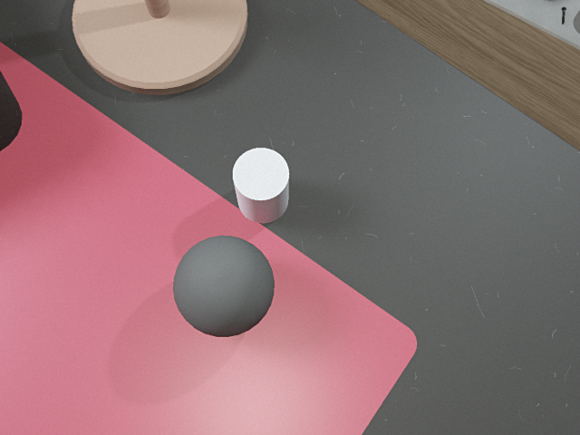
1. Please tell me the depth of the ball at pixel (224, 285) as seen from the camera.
Its depth is about 0.329 metres.
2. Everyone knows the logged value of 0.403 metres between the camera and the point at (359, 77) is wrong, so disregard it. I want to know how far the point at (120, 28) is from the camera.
That's 0.426 metres.
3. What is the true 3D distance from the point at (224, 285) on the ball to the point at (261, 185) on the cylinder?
Straight line: 0.065 metres.
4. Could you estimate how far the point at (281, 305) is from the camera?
0.383 metres, roughly.
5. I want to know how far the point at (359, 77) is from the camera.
About 0.432 metres.
